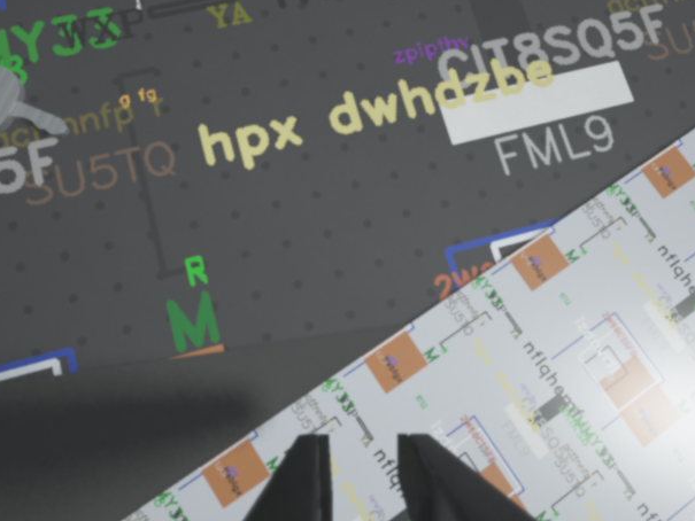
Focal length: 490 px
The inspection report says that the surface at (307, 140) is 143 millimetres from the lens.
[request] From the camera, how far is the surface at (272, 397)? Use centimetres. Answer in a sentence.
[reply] The range from the camera to the surface at (272, 397) is 12.8 cm.
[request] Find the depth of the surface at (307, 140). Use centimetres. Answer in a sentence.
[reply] The surface at (307, 140) has a depth from the camera of 14.3 cm.
